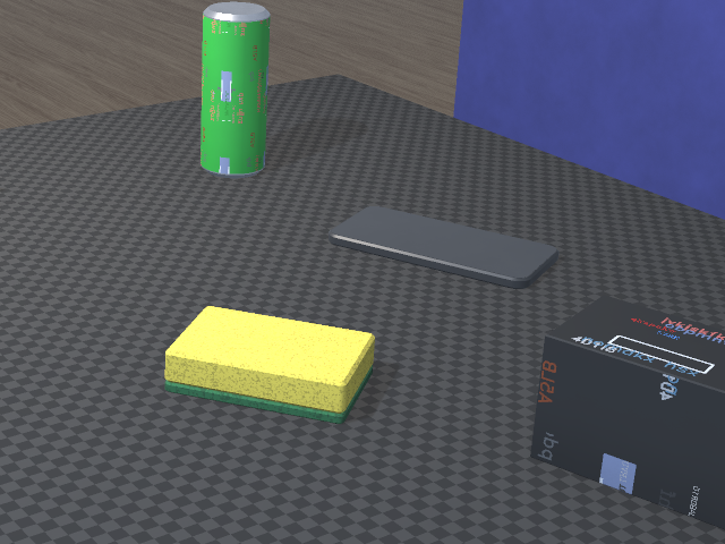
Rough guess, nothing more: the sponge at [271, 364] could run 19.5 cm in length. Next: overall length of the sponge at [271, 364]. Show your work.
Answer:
Distance: about 81.1 cm
Edge pixels: (170, 346), (367, 380)
Size in the image = sqrt((367 - 170)^2 + (380 - 346)^2) = 200 px
Focal length: about 1420 px
Actual size = distance * size in the image / focal length = 81.1 * 200 / 1420 = 11.4 cm
